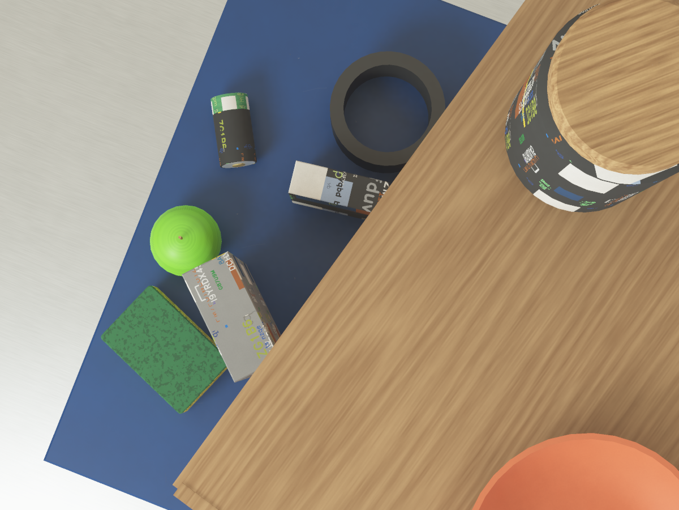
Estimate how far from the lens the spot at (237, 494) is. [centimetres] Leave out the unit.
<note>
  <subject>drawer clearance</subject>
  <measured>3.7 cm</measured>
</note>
65.2
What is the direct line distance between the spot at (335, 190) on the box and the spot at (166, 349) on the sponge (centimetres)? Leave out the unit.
20.2
